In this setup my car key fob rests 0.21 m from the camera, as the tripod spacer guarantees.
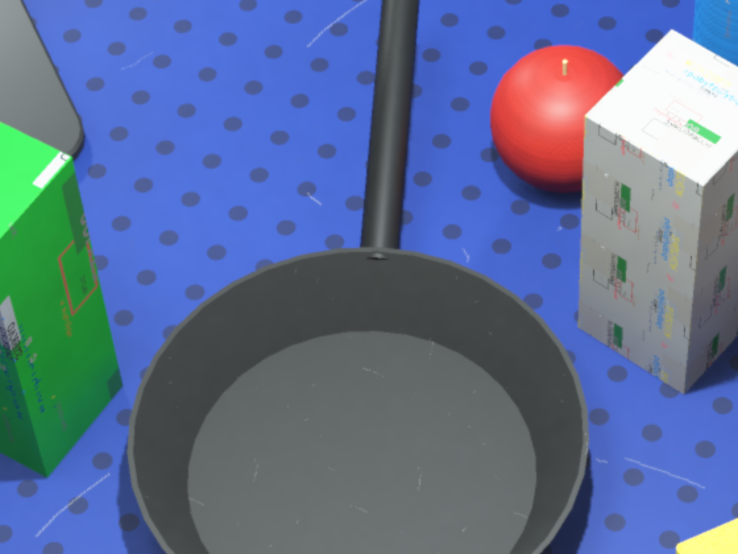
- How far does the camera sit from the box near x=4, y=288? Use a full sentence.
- The box near x=4, y=288 has a depth from the camera of 1.25 m.
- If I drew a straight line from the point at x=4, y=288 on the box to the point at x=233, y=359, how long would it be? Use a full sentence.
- The point at x=4, y=288 on the box and the point at x=233, y=359 are 0.19 m apart.
